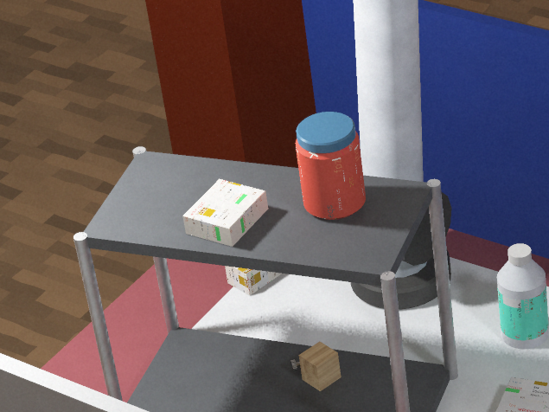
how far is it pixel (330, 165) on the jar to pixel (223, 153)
1.48 m
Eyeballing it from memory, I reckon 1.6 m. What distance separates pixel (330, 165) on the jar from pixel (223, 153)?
1.48 m
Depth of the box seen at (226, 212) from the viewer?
2.54 m
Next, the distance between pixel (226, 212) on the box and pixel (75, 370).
0.45 m
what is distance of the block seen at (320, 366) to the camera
2.73 m
